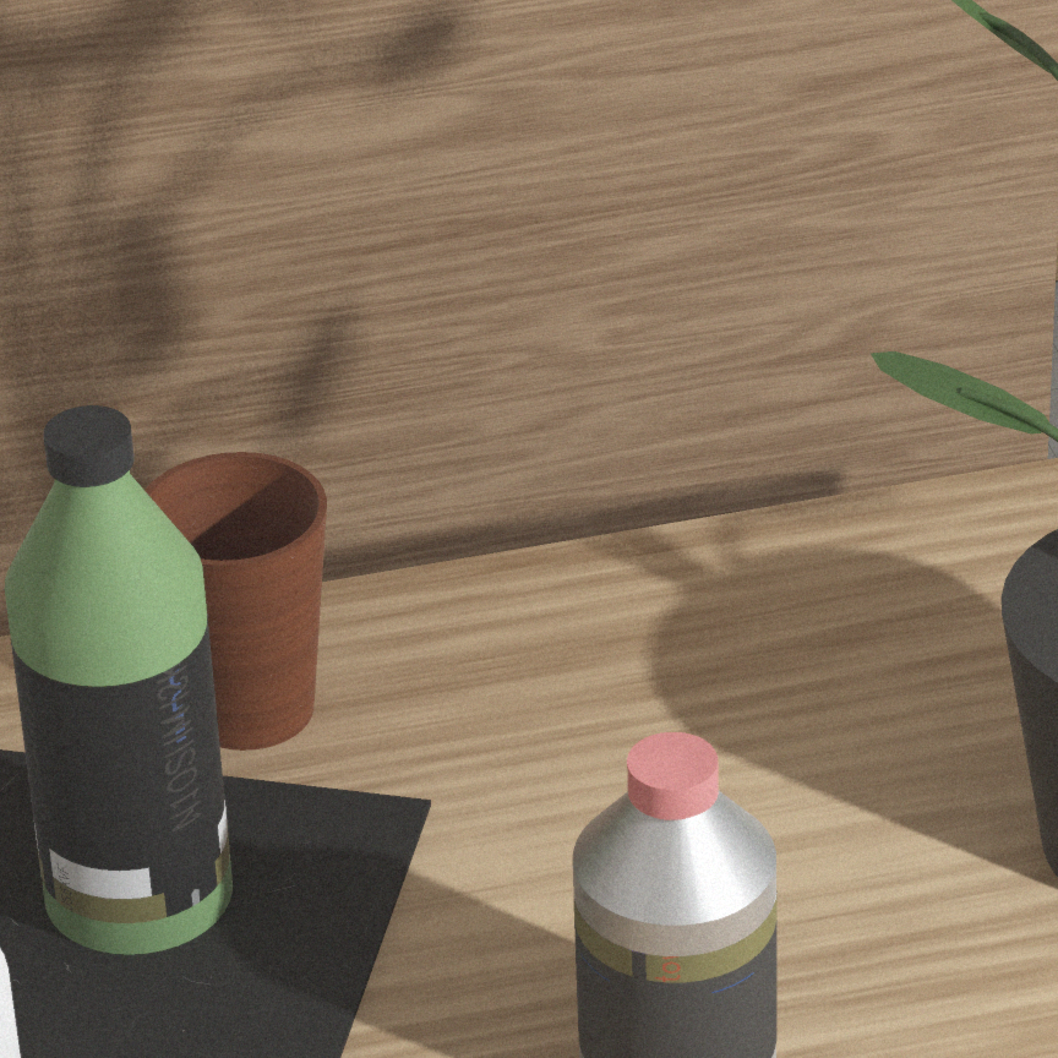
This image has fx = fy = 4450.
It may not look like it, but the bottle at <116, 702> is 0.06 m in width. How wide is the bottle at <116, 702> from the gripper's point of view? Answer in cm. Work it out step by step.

True span: about 6.0 cm (as stated)
So the width is 6.0 cm.
